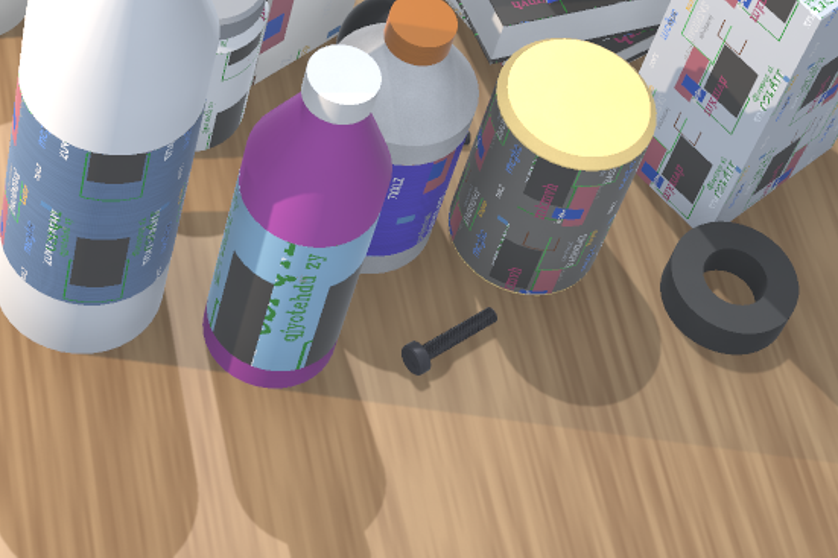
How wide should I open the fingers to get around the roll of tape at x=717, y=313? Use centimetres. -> About 6.3 centimeters
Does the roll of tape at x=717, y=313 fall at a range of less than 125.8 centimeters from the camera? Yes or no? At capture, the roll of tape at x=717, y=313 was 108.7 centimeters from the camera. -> Yes
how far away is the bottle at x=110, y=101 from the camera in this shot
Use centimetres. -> About 88.5 centimeters
